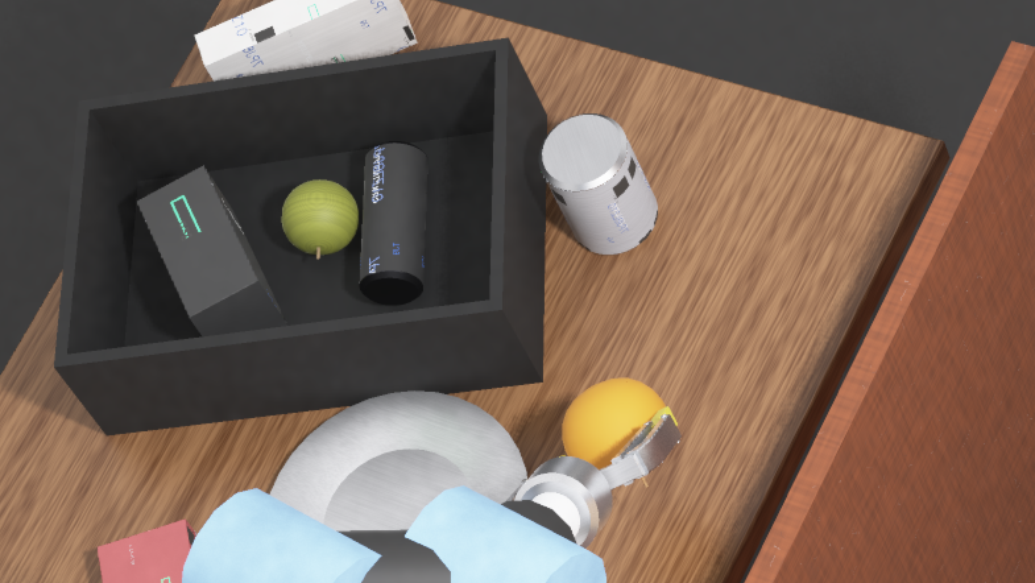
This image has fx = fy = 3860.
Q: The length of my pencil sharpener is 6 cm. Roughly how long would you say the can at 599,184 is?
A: It measures roughly 12 cm.
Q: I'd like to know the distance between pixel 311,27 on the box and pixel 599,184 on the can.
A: About 34 cm apart.
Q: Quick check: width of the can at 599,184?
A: The can at 599,184: about 7 cm.
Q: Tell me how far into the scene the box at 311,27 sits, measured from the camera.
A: About 330 cm from the camera.
